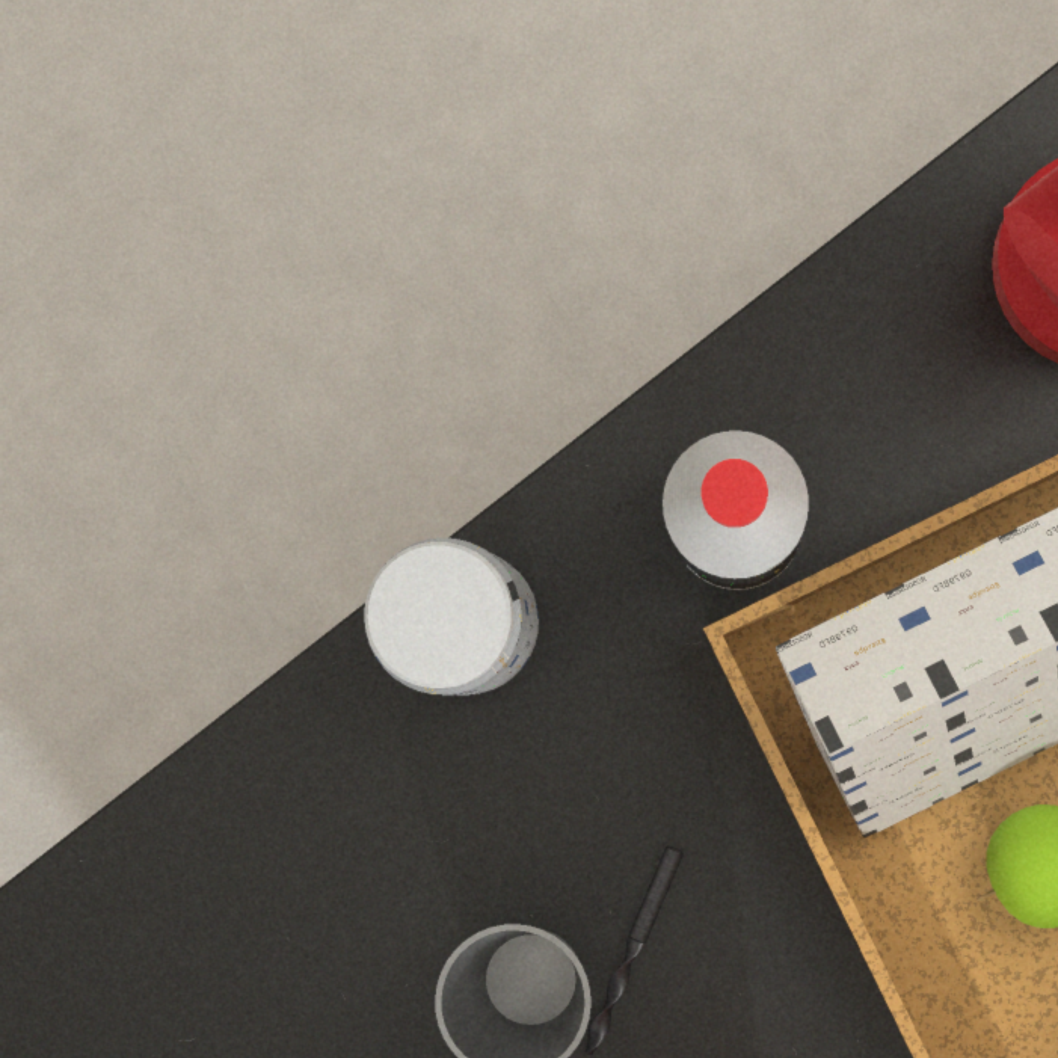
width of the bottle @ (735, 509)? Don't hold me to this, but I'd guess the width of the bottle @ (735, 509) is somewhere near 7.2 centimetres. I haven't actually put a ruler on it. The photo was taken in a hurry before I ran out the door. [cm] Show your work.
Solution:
Depth ≈ 103.3 cm
Edges: (664, 486), (802, 532)
Size in pixels = sqrt((802 - 664)^2 + (532 - 486)^2) = 145 px
Focal length ≈ 2200 px
Physical size = depth * size in pixels / focal length = 103.3 * 145 / 2200 = 6.8 cm
